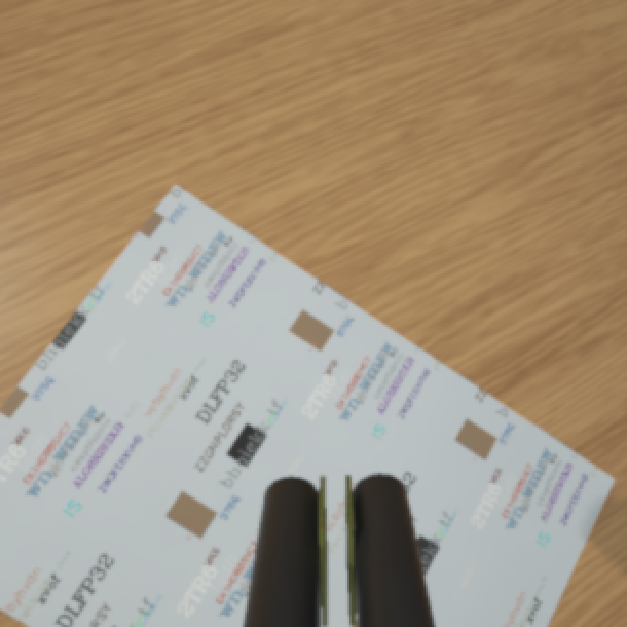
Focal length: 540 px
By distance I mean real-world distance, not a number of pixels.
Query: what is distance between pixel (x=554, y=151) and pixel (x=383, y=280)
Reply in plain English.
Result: Just about 14 cm.
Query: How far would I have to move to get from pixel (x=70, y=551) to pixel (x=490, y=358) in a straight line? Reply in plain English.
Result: It comes to 23.4 cm.
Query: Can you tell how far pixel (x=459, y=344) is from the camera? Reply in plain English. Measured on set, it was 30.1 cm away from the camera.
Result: 30.1 cm, going by the figure you gave.
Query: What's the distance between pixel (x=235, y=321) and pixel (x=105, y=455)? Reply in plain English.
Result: 8.9 cm
